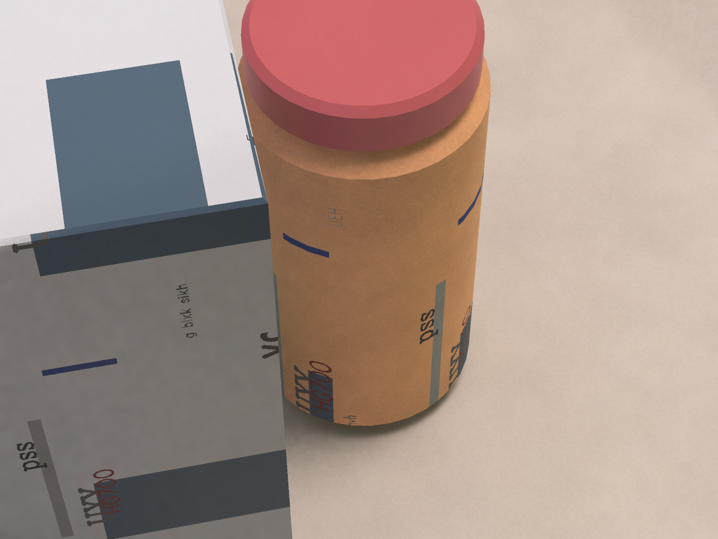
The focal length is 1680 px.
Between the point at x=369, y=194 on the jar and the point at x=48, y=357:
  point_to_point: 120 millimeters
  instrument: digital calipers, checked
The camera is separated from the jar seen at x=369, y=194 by 393 millimeters.
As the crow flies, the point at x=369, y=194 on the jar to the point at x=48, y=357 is 120 millimeters.
